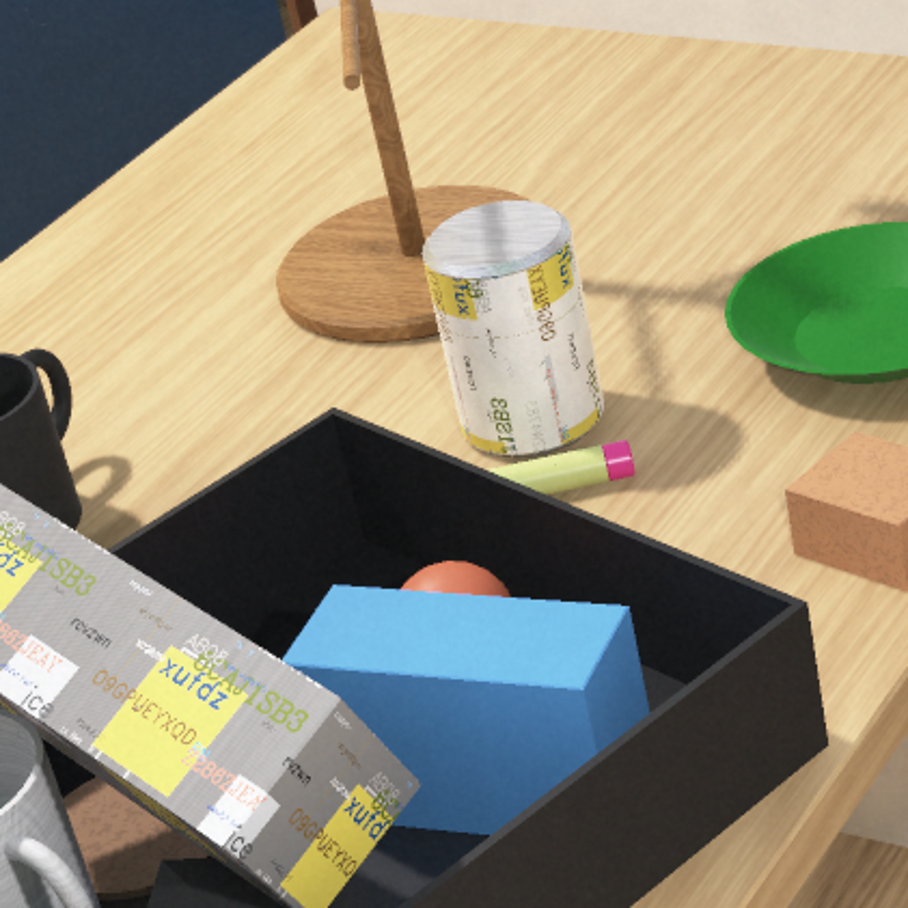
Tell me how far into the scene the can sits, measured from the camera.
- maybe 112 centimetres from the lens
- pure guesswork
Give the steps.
Actual size: about 12.6 cm
Edges: (488, 203), (538, 453)
Apparent size = sqrt((538 - 488)^2 + (453 - 203)^2) = 255 px
Focal length: about 2860 px
Depth = focal length * actual size / apparent size = 2860 * 12.6 / 255 = 141.3 cm
